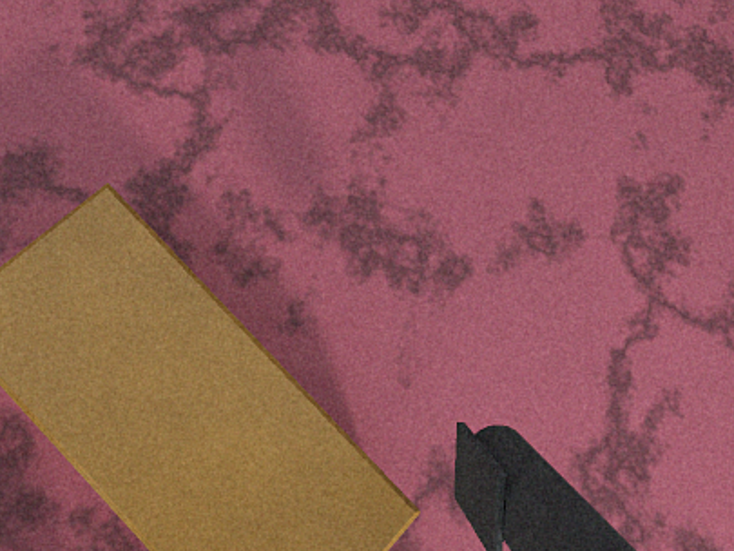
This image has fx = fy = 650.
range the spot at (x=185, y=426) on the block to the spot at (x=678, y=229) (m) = 0.15
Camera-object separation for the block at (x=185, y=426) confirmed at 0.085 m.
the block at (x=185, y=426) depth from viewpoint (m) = 0.085
